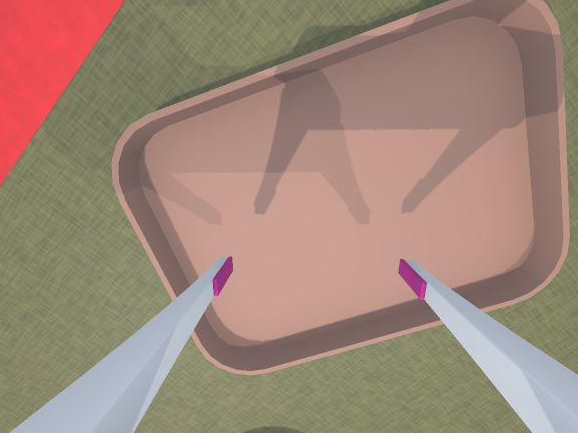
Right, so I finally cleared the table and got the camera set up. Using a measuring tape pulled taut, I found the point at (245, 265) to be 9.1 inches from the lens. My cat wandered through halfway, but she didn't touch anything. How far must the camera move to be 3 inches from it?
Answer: 6.1 inches
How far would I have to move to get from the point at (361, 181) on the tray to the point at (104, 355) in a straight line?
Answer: Roughly 13 inches
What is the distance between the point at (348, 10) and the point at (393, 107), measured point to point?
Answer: Roughly 3.1 inches
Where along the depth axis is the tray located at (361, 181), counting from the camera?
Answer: Roughly 8.2 inches
